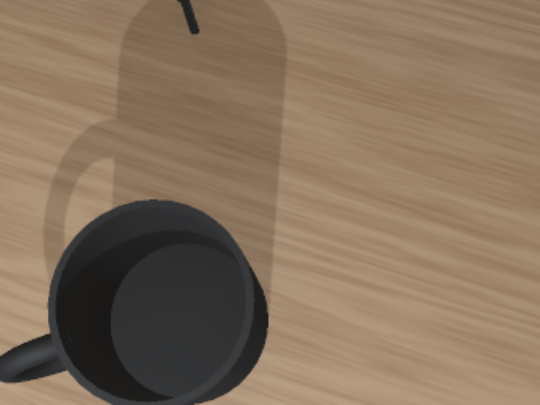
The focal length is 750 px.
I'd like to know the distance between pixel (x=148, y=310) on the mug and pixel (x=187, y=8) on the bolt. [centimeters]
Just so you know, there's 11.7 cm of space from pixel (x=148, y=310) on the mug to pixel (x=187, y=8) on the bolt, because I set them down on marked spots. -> 11.7 cm.
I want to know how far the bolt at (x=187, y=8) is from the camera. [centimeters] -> 29 cm.
